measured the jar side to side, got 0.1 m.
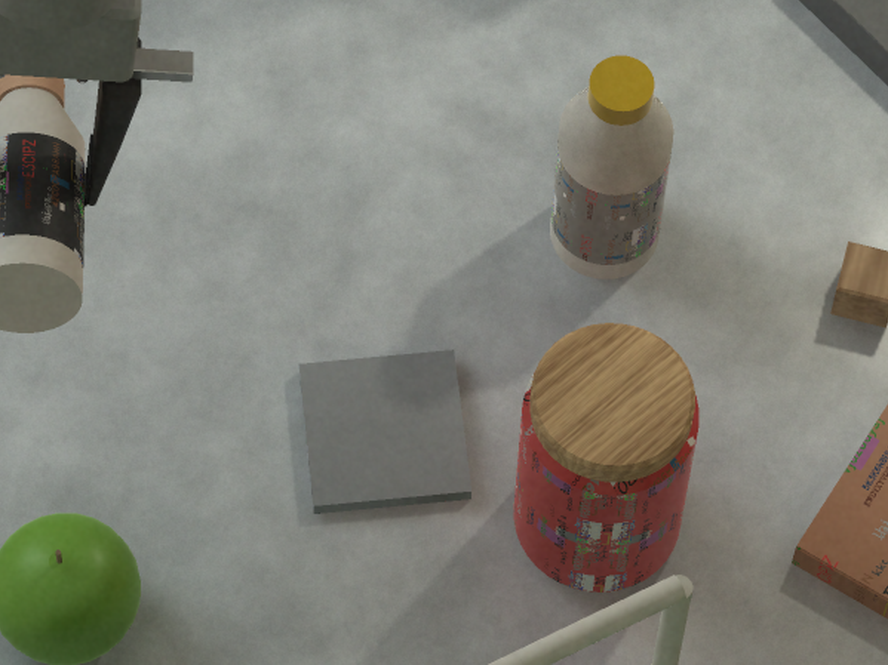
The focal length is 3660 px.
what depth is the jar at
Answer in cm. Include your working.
True size ≈ 10.0 cm (your figure)
Edge pixels: (520, 442), (690, 473)
Apparent size = √((690 - 520)² + (473 - 442)²) = 173 px
Distance from the camera = focal length × true size / apparent size = 3660 × 10.0 / 173 = 211.6 cm
